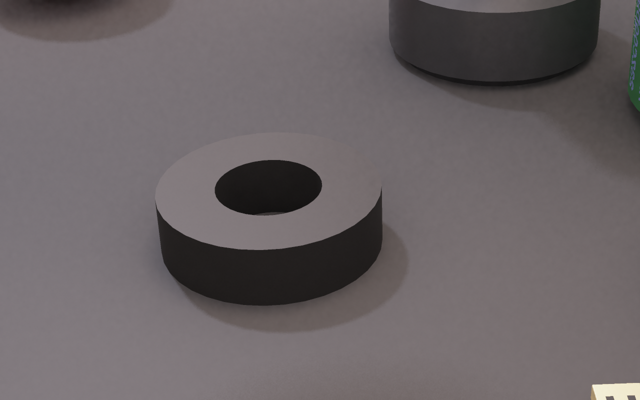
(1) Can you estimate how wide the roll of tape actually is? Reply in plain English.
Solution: The width across the roll of tape works out to 65 mm.
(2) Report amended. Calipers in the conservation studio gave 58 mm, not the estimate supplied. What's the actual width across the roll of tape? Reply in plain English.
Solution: In reality, the roll of tape is 58 mm wide.
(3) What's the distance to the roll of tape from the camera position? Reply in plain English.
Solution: The scene depth at the roll of tape is 318 mm.
